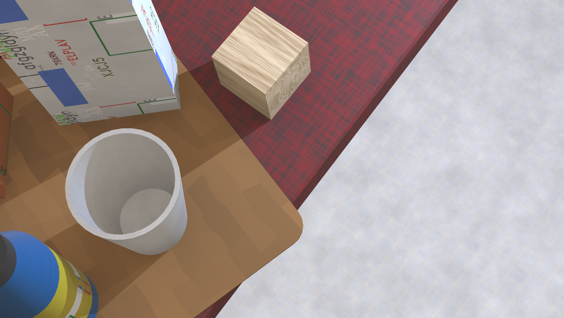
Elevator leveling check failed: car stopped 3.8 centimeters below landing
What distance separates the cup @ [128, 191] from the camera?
56.9 centimeters
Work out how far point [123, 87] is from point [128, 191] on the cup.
6.6 centimeters
